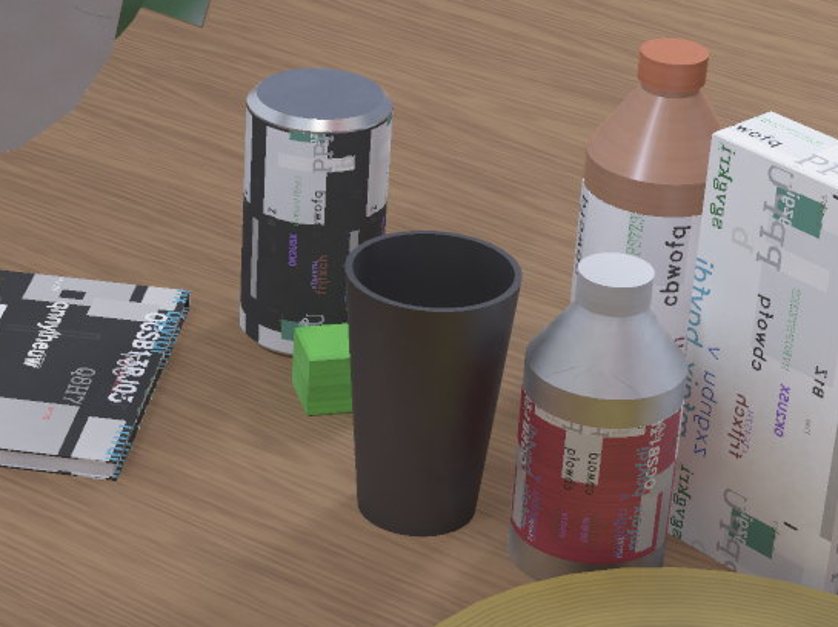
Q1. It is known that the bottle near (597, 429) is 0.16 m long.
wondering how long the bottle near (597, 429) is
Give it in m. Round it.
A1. The true length of the bottle near (597, 429), not its pixel size, is 0.16 m.

